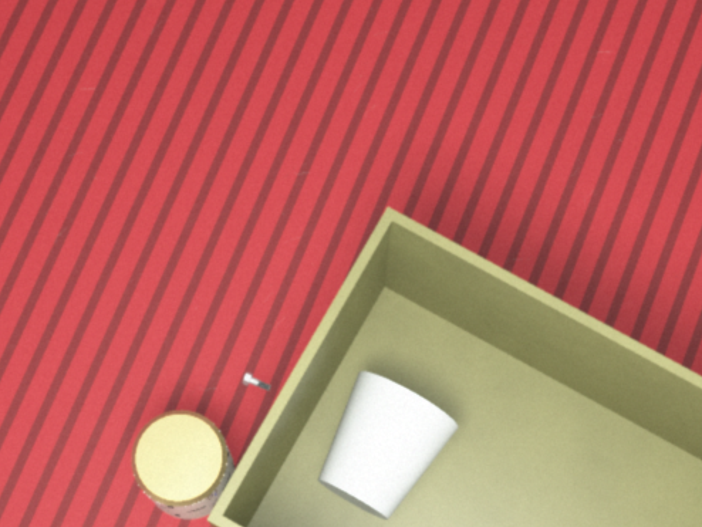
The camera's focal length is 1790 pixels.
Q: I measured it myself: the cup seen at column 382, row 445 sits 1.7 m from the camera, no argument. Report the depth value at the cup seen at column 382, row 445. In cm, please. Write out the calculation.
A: Distance from the camera = 170.0 cm (from the question)
There's nothing to calculate: the depth is 170.0 cm.
